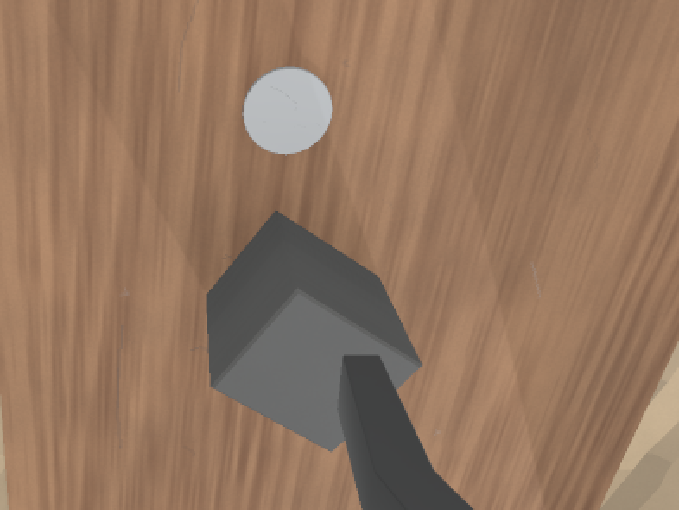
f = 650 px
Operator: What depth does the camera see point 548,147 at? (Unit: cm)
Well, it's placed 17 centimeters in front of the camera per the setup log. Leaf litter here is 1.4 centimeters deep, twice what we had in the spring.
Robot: 17
